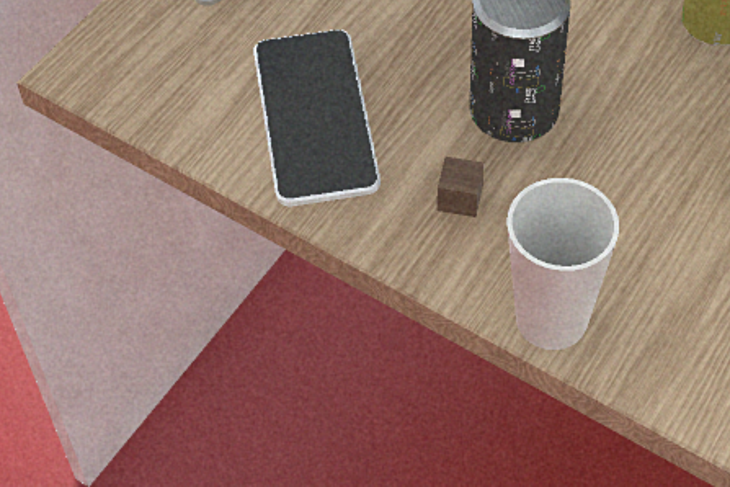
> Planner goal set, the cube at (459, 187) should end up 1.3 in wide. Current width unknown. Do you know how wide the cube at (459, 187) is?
I'd say 1.1 in.
